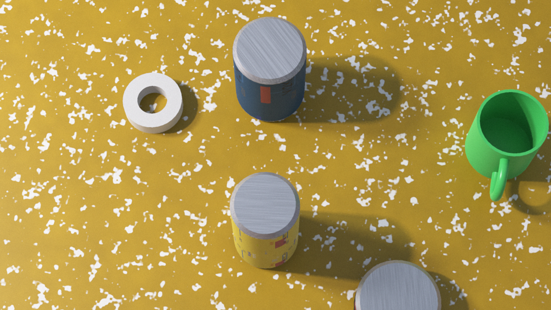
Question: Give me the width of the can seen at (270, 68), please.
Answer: 3 inches

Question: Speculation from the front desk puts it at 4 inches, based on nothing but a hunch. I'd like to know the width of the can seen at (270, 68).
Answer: 3 inches

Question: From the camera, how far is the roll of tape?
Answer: 48 inches

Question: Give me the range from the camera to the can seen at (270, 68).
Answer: 44 inches

